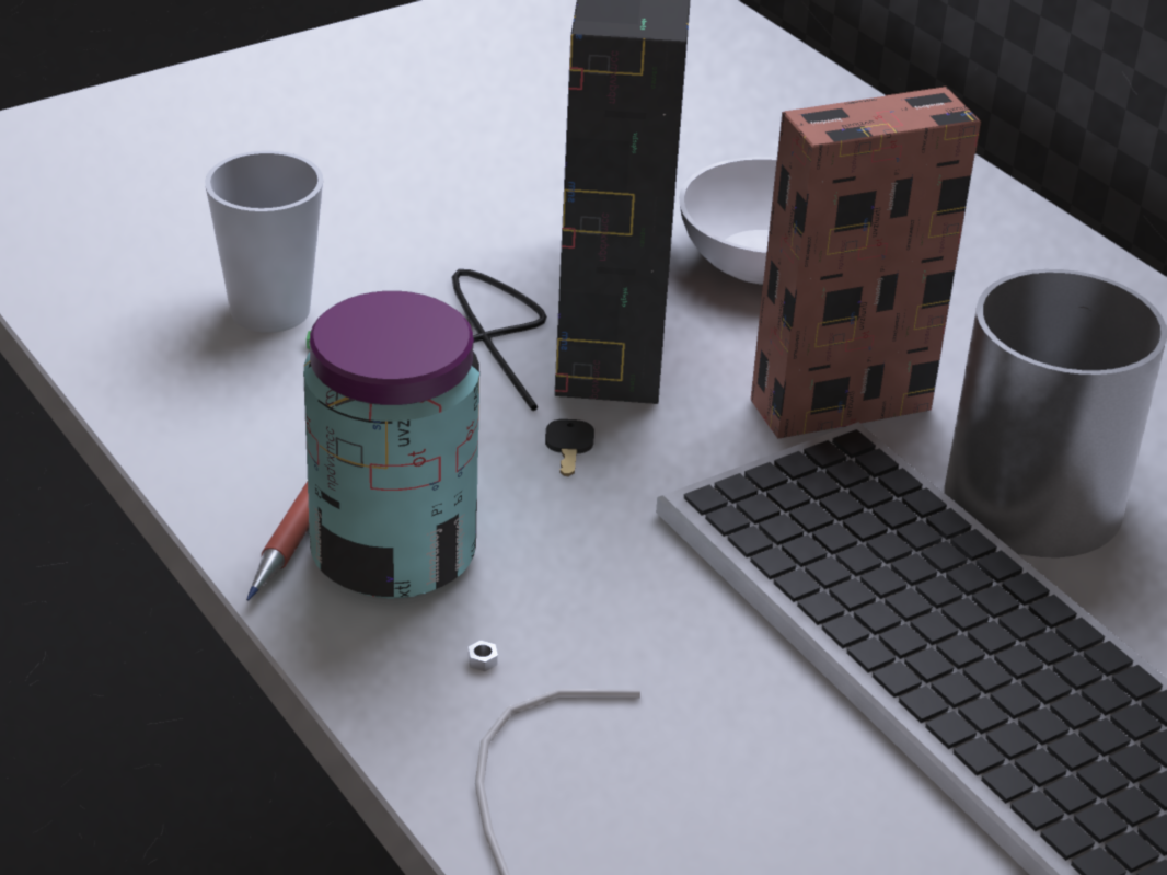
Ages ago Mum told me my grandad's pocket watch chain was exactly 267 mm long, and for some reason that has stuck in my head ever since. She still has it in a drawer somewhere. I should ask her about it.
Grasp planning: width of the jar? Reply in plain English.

That'd be about 81 mm.

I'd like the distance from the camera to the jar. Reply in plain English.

Roughly 1043 mm.

